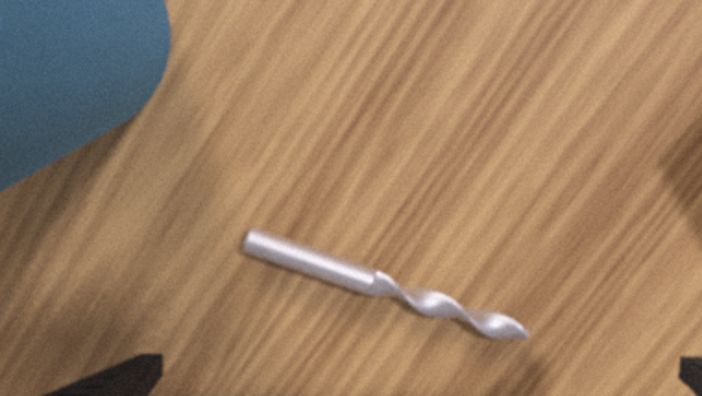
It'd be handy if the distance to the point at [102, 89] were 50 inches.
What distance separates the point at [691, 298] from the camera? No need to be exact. Roughly 7 inches.
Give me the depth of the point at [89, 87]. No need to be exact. I'd say 4 inches.
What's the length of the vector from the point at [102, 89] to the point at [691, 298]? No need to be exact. They're about 6 inches apart.
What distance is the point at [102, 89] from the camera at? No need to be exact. About 5 inches from the camera.
